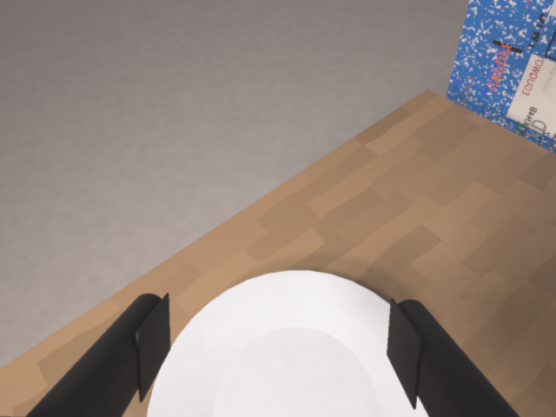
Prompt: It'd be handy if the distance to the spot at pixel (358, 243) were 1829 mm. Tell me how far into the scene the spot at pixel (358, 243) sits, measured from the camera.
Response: approx. 438 mm

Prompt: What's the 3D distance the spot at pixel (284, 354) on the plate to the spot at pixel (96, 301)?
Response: approx. 1277 mm

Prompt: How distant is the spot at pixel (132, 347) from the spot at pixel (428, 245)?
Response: approx. 387 mm

